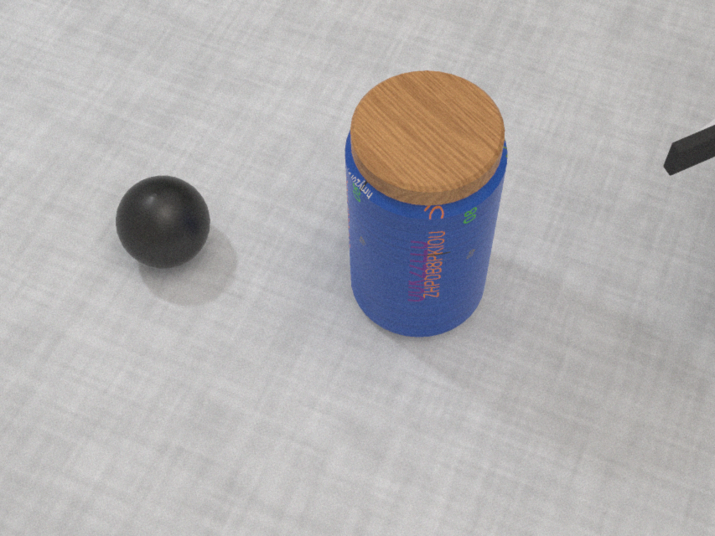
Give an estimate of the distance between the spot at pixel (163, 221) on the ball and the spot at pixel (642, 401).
about 29.7 centimetres
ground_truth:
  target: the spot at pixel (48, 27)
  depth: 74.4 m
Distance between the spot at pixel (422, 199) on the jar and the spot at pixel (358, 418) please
about 15.8 centimetres
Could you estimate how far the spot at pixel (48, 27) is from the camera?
I think there's been a mix-up: it looks like 74.4 centimetres, not 74.4 m.
